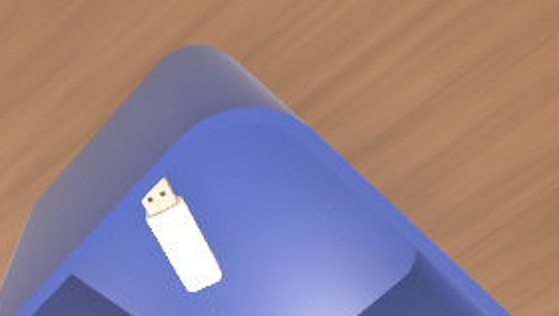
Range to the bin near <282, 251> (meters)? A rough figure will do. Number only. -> 0.21
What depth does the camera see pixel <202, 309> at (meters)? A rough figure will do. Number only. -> 0.21
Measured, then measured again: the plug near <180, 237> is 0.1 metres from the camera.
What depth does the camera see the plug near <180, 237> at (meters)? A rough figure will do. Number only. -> 0.1
